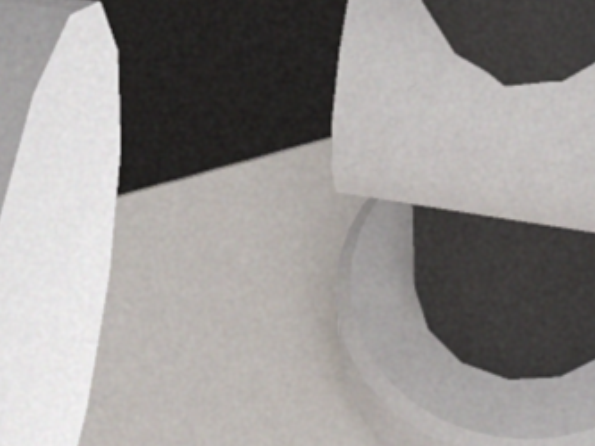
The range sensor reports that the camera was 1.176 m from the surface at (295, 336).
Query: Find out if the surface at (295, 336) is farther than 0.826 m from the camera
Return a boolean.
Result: True
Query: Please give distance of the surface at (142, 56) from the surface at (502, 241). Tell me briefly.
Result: Straight line: 0.742 m.
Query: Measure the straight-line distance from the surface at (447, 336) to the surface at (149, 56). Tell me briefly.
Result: Straight line: 0.682 m.
